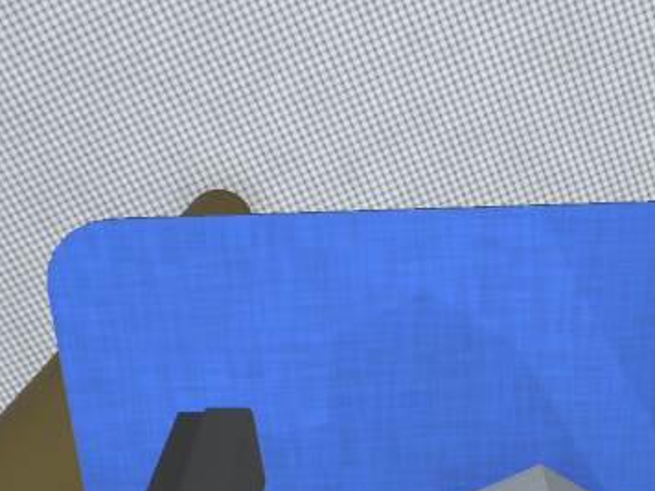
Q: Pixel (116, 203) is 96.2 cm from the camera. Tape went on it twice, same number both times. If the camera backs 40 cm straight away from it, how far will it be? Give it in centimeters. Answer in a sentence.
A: That would be 136.2 cm.
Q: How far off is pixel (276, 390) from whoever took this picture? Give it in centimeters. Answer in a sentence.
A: The camera is 15.3 cm from pixel (276, 390).
